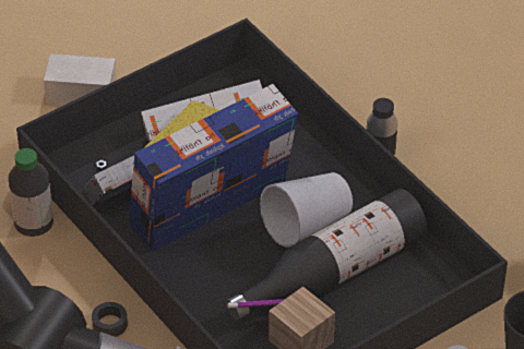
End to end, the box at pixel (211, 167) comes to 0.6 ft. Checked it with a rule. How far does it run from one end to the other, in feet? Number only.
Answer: 0.6
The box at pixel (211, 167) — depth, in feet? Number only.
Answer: 6.5
